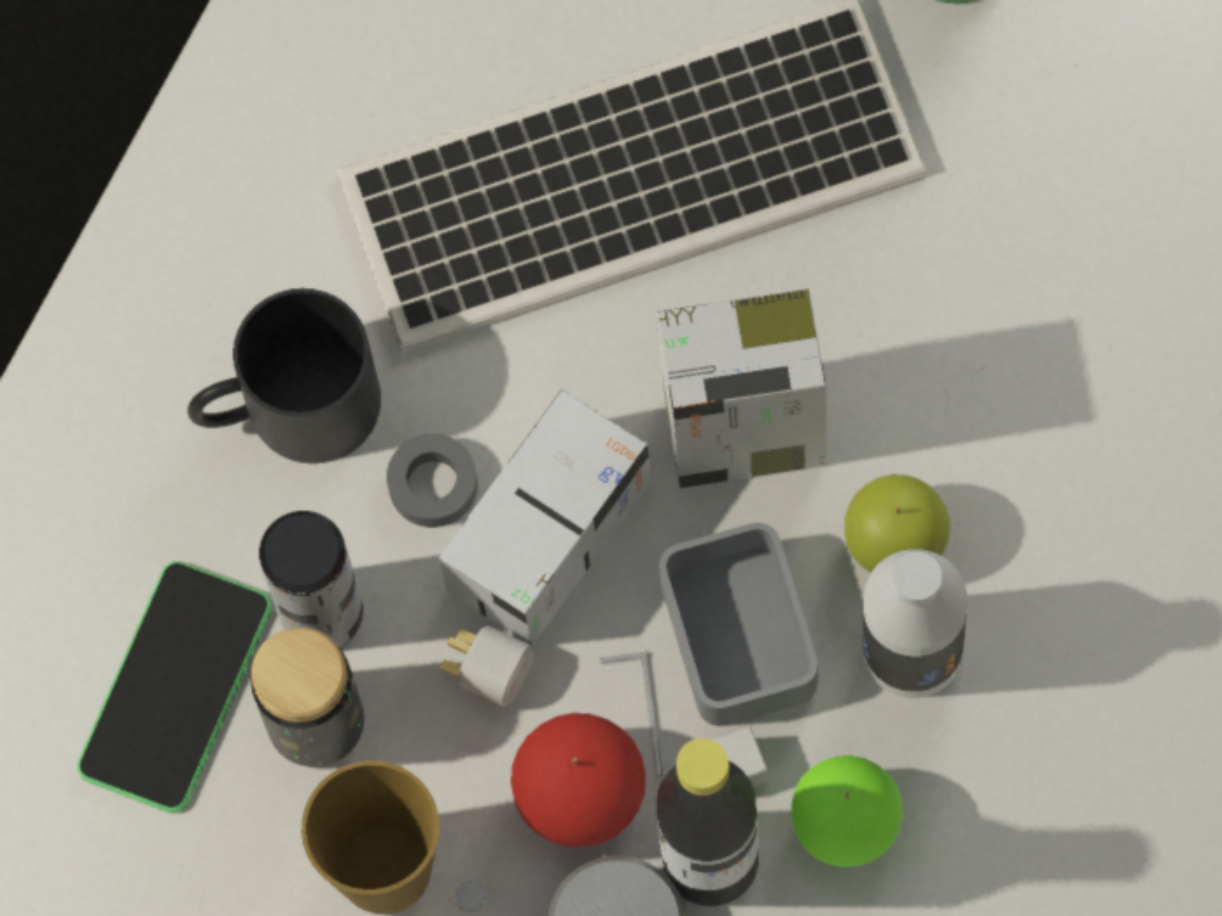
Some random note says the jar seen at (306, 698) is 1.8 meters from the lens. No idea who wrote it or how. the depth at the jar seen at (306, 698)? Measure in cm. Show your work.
Real size ≈ 6.0 cm
Edge pixels: (259, 713), (353, 681)
Size in the image = √((353 - 259)² + (713 - 681)²) = 99 px
Focal length ≈ 5240 px
Distance = focal length · real size / size in the image = 5240 · 6.0 / 99 = 317.6 cm
